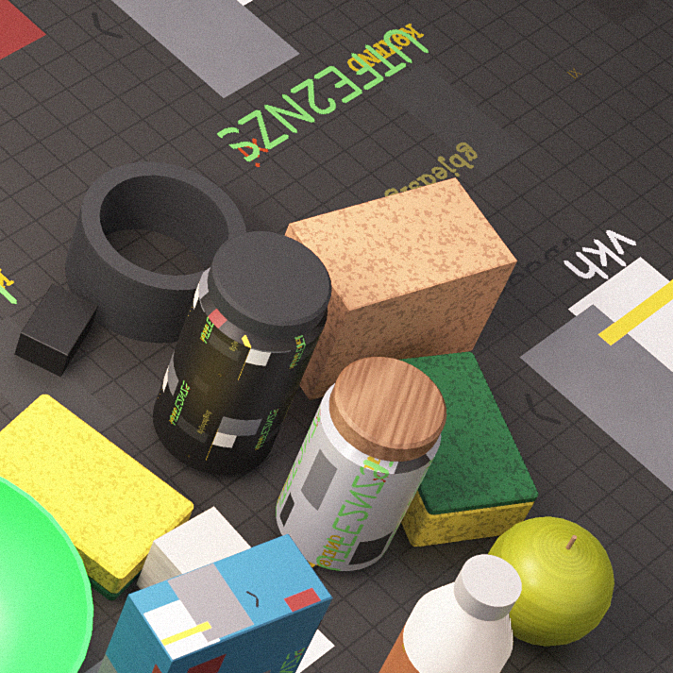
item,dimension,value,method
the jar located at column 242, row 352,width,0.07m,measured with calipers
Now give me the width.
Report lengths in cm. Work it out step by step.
True span ≈ 7.0 cm (as stated)
There's nothing to calculate: the width is 7.0 cm.
